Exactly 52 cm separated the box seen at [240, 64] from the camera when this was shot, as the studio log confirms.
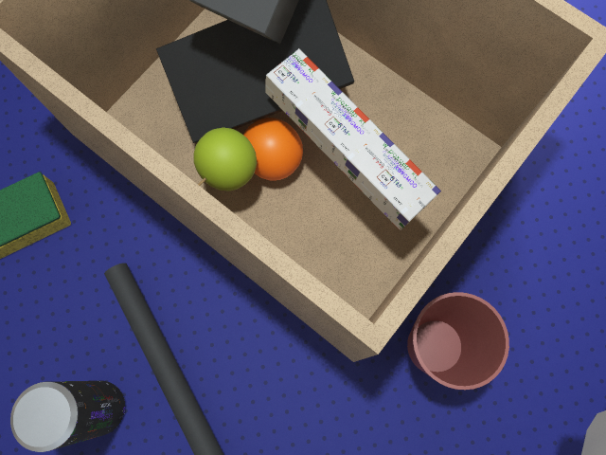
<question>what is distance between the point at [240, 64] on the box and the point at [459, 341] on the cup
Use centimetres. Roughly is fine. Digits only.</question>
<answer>32</answer>
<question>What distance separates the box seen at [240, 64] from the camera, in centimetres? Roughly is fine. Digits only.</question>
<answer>52</answer>
